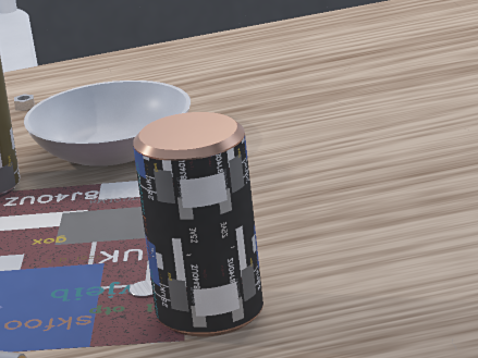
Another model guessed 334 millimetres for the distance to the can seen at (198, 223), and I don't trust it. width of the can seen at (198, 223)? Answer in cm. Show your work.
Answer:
Depth: about 100.1 cm
Opposite edges: (145, 231), (253, 217)
Span in the image = sqrt((253 - 145)^2 + (231 - 217)^2) = 109 px
Focal length: about 1690 px
True span = depth * span in the image / focal length = 100.1 * 109 / 1690 = 6.5 cm
